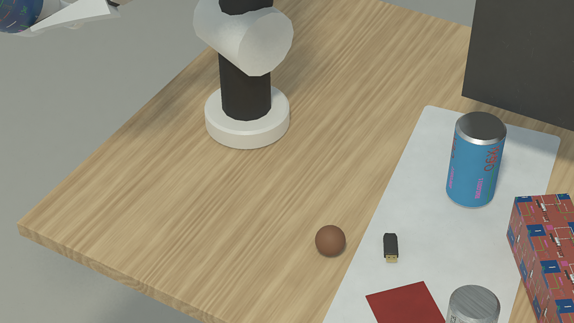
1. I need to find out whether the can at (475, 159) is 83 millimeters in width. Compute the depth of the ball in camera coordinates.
1148 millimeters
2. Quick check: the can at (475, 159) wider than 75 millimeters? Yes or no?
no
